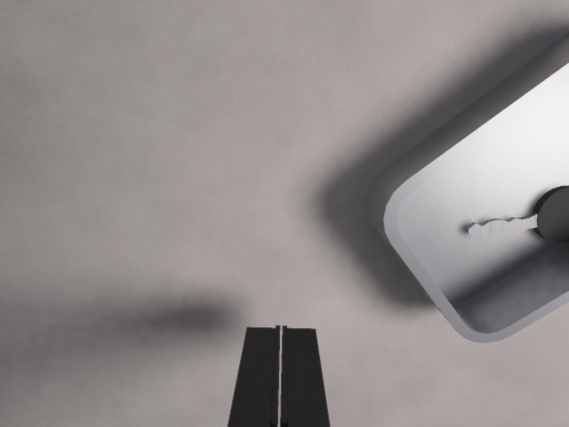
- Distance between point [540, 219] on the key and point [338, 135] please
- It's about 87mm.
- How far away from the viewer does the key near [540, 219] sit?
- 125mm or so.
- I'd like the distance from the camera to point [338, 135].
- Point [338, 135] sits about 121mm away.
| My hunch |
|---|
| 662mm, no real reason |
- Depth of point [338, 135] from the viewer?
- It's roughly 121mm from the lens.
